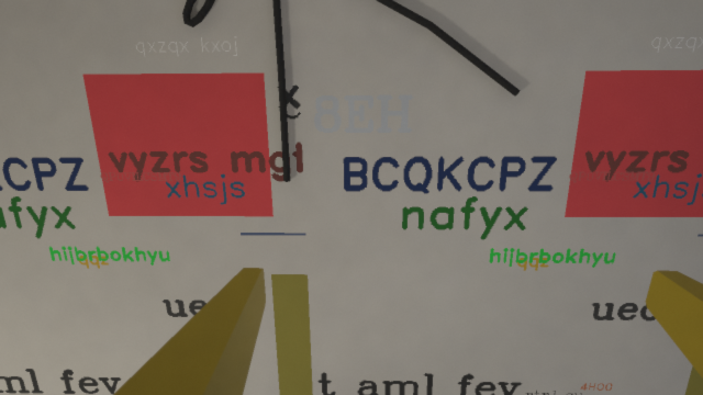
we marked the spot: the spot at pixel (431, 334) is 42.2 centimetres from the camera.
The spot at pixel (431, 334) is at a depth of 42.2 centimetres.
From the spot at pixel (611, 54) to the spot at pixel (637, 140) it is 7 centimetres.
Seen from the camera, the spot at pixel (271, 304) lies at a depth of 41.7 centimetres.
